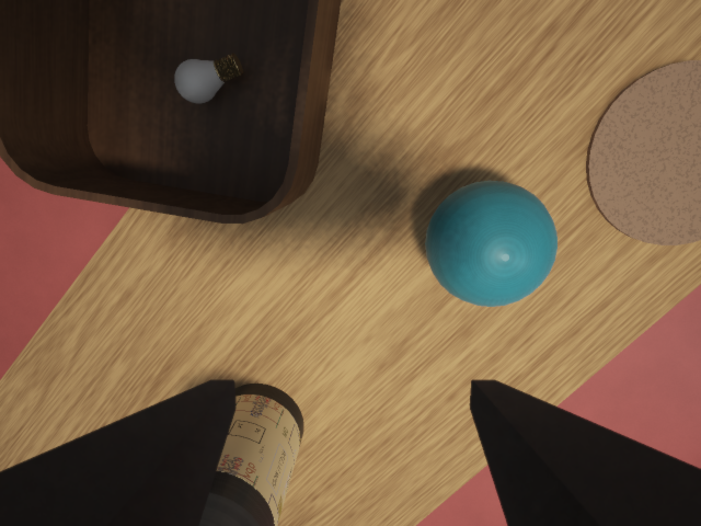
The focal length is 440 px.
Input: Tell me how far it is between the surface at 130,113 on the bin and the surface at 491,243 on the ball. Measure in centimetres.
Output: Approx. 22 centimetres.
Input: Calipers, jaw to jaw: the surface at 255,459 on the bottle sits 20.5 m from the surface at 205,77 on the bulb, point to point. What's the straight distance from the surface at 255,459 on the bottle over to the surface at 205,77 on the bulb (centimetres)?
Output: That 20.5 m doesn't fit this picture. I'd estimate 20.5 centimetres.
